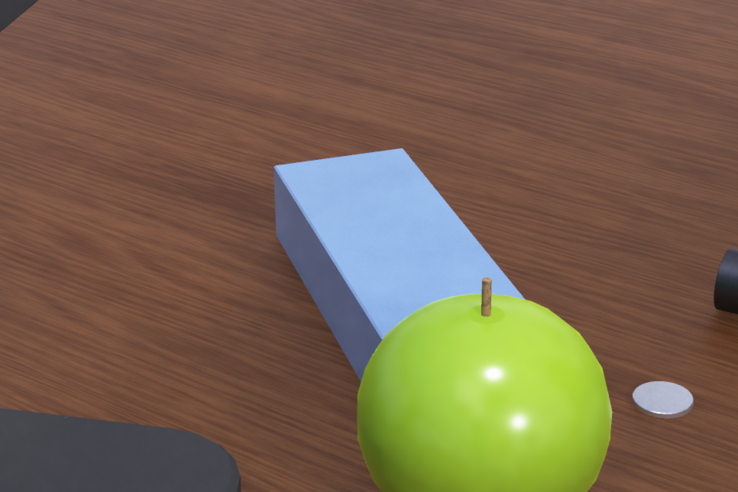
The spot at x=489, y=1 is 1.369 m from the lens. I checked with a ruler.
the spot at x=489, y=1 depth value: 1.369 m
